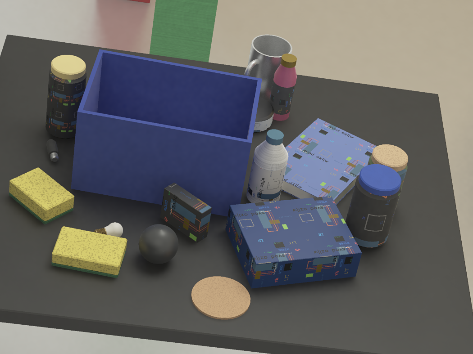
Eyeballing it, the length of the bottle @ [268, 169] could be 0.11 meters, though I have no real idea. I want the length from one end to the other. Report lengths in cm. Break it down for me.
Distance from the camera ≈ 233.9 cm
Endpoints: (261, 202), (276, 129)
Size in the image = √((276 - 261)² + (202 - 129)²) = 75 px
Focal length ≈ 1310 px
Actual size = distance from the camera × size in the image / focal length = 233.9 × 75 / 1310 = 13.4 cm
